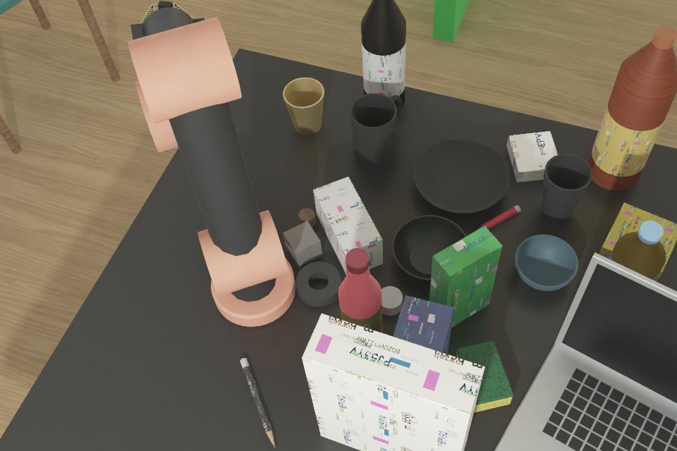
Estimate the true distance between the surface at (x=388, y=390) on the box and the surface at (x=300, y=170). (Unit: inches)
23.5
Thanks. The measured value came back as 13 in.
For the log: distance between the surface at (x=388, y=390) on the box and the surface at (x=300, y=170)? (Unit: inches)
13
